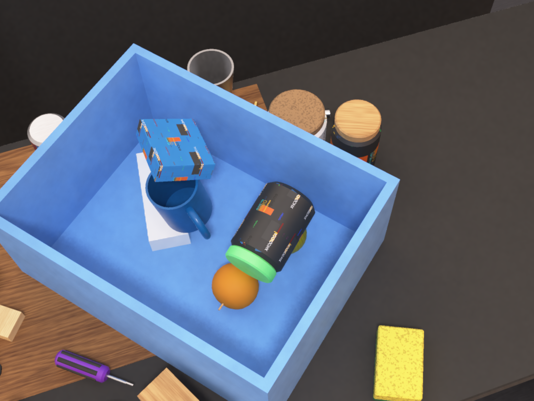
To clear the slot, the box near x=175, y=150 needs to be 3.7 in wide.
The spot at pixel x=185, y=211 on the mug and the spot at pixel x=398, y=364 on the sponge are 13 in apart.
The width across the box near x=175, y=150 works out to 3.1 in.
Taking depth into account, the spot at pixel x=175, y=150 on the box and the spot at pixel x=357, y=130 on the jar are 9.8 in apart.
